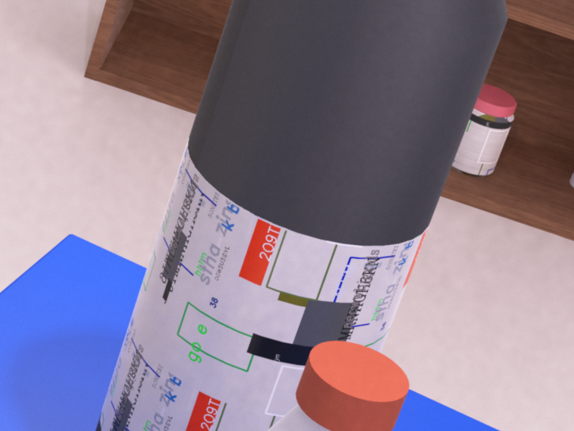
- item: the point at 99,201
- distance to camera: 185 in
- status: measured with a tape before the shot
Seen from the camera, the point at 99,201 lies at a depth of 185 in.
